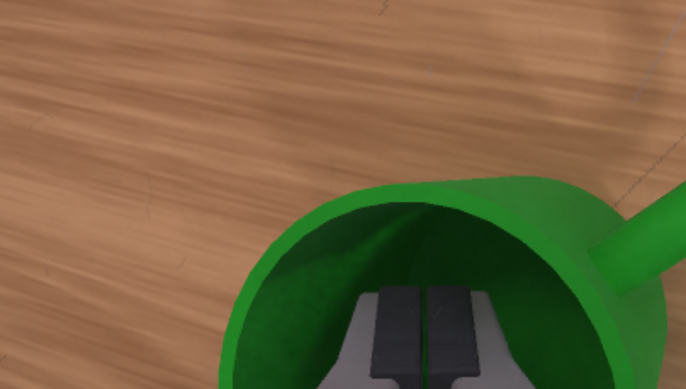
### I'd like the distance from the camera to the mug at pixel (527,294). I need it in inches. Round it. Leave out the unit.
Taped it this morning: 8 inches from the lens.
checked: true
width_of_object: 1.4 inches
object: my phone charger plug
8

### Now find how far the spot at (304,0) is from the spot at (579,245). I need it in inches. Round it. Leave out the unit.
5

